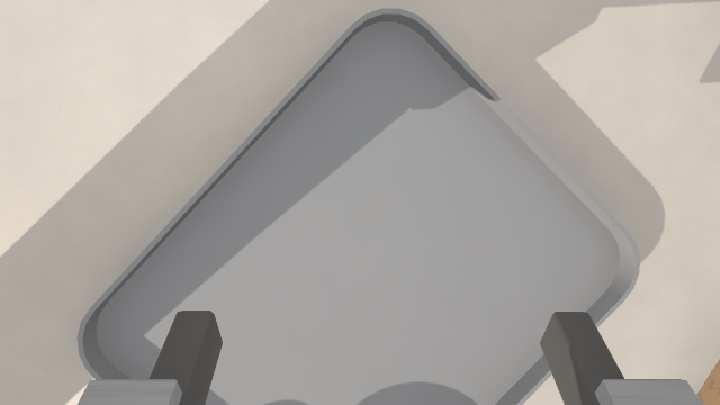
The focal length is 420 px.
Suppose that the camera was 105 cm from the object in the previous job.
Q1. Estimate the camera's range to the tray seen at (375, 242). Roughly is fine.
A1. about 20 cm

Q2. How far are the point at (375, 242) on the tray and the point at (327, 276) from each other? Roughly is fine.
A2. about 3 cm

